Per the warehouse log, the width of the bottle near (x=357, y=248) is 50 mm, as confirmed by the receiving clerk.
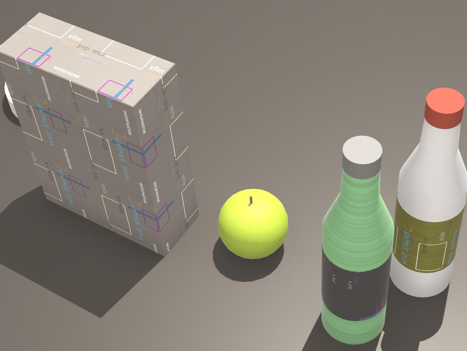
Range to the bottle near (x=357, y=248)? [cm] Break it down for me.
Actual size ≈ 5.0 cm (given)
Edge pixels: (322, 239), (392, 241)
Apparent size = √((392 - 322)² + (241 - 239)²) = 70 px
Focal length ≈ 880 px
Distance = focal length · actual size / apparent size = 880 · 5.0 / 70 = 62.9 cm
